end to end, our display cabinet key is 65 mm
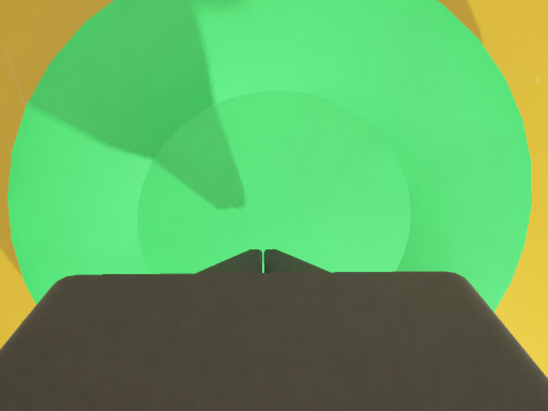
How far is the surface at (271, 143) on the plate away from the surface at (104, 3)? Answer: Estimated: 68 mm.
